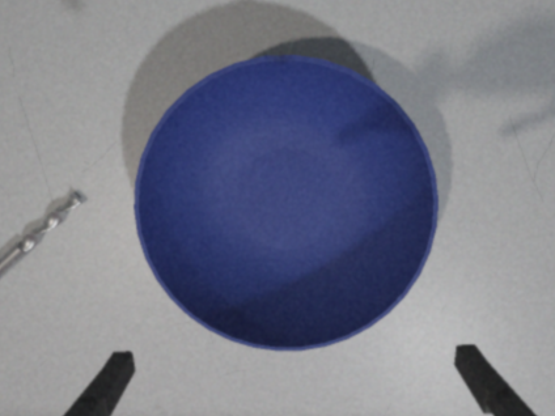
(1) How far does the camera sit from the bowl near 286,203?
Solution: 0.301 m.
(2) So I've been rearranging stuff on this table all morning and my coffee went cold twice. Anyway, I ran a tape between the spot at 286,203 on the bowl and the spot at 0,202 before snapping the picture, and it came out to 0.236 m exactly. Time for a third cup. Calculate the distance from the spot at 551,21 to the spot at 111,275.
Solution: 0.394 m.
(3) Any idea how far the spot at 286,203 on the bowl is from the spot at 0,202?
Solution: 0.236 m.
